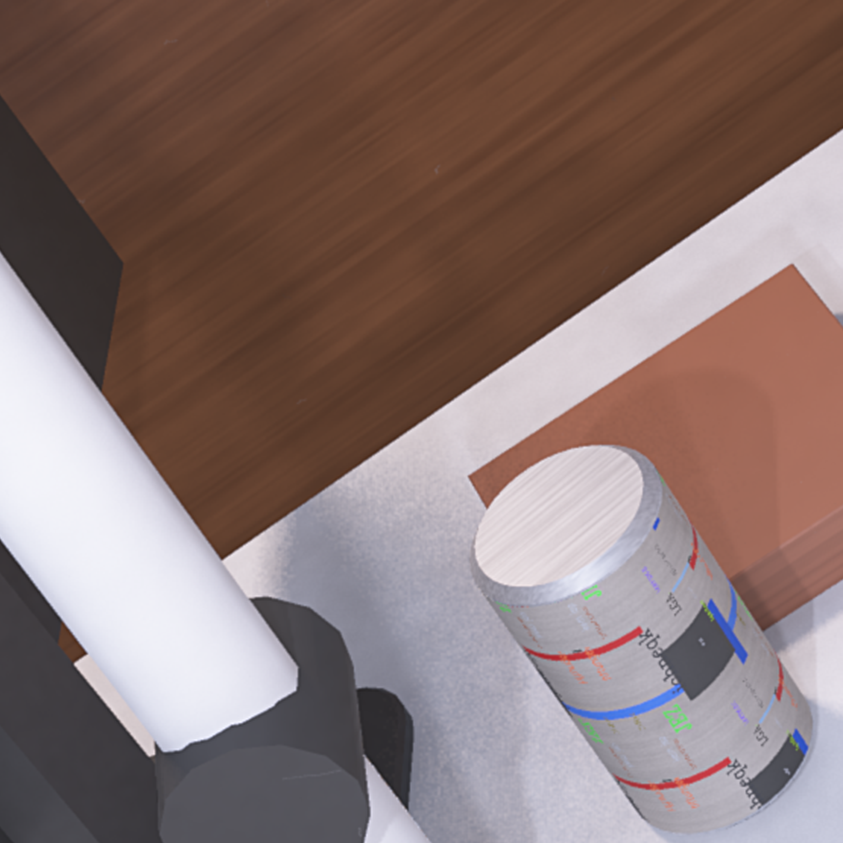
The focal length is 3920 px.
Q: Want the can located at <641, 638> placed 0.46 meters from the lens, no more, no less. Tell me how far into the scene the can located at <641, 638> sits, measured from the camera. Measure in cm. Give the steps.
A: True size ≈ 6.4 cm
Opposite edges: (557, 698), (729, 583)
Size in the image = √((729 − 557)² + (698 − 583)²) = 207 px
Depth = focal length × true size ÷ size in the image = 3920 × 6.4 ÷ 207 = 121.2 cm
